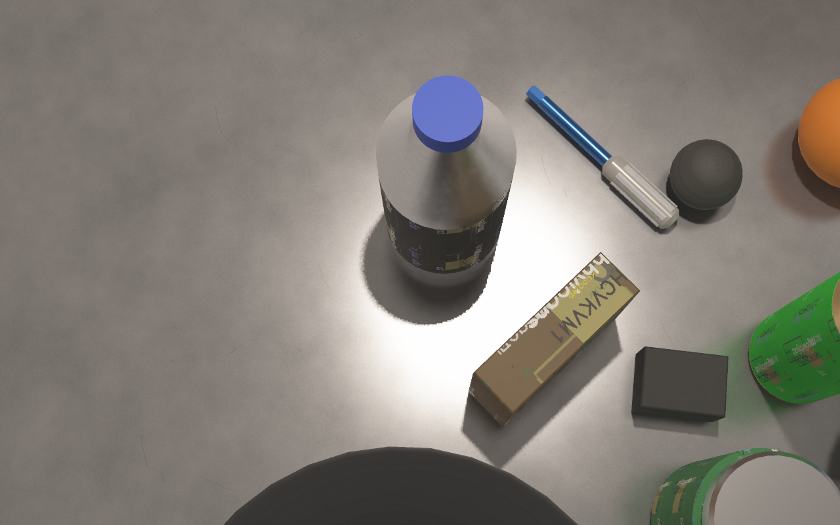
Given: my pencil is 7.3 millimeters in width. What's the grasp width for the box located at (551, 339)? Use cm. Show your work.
Depth ≈ 51.4 cm
Endpoints: (531, 317), (572, 359)
Size in the image = √((572 - 531)² + (359 - 317)²) = 59 px
Focal length ≈ 1050 px
Physical size = depth × size in the image / focal length = 51.4 × 59 / 1050 = 2.9 cm
